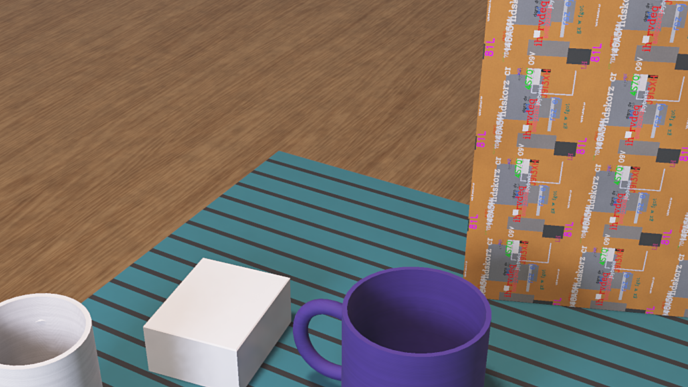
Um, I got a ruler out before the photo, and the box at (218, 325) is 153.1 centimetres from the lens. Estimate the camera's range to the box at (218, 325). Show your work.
Depth = 153.1 cm, as given
No estimate is needed, so the answer is 153.1 cm.
